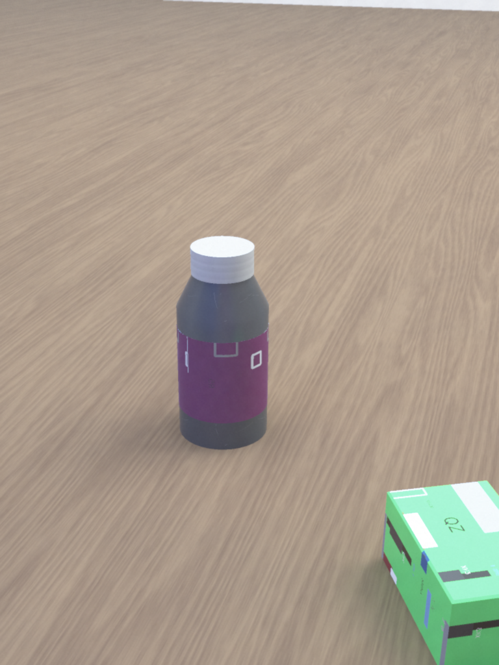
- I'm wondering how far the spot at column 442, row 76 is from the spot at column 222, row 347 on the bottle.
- about 125.8 centimetres
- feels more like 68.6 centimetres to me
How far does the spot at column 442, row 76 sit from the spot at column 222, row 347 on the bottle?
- about 125.8 centimetres
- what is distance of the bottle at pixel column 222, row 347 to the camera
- about 41.5 centimetres
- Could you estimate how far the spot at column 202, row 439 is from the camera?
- about 43.9 centimetres
